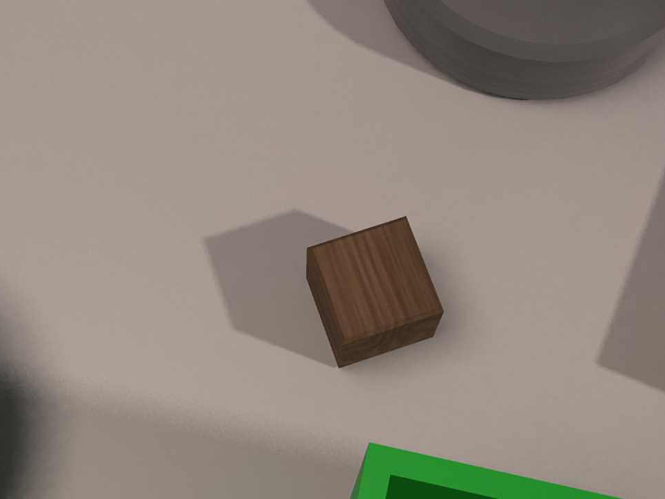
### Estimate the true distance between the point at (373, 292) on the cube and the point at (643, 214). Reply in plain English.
The distance from the point at (373, 292) on the cube to the point at (643, 214) is 4.1 in.

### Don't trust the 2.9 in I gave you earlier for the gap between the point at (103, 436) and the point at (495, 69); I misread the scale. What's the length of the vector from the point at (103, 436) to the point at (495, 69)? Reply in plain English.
The point at (103, 436) and the point at (495, 69) are 6.8 in apart.

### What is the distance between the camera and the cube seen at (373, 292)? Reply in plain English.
The z-distance from the camera to the cube seen at (373, 292) is 13.6 in.

